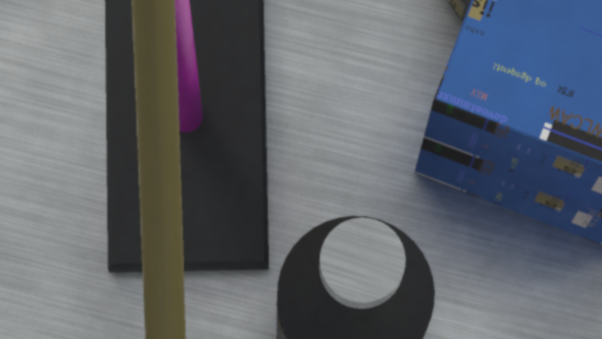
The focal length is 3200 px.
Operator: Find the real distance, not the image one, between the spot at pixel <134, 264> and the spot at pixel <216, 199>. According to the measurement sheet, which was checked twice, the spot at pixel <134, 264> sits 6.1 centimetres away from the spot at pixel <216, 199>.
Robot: The stated value is 6.1 centimetres.
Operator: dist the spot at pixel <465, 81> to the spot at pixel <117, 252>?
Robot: 28.9 centimetres
